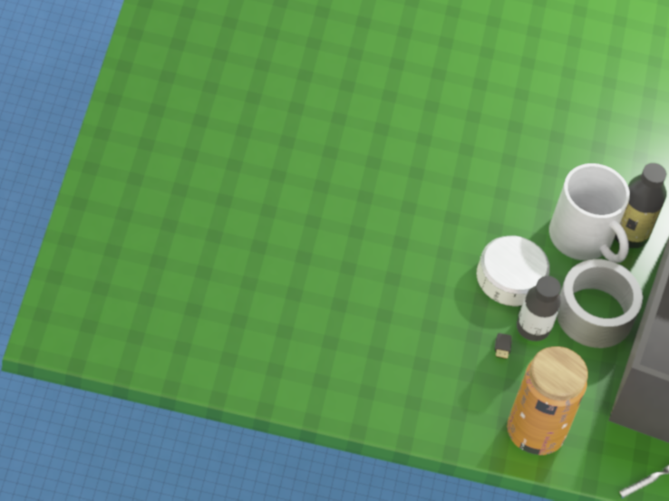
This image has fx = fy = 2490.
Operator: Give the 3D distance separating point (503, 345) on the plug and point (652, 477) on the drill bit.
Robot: 0.8 feet
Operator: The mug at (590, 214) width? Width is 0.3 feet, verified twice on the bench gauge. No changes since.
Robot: 0.3 feet
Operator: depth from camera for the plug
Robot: 10.2 feet
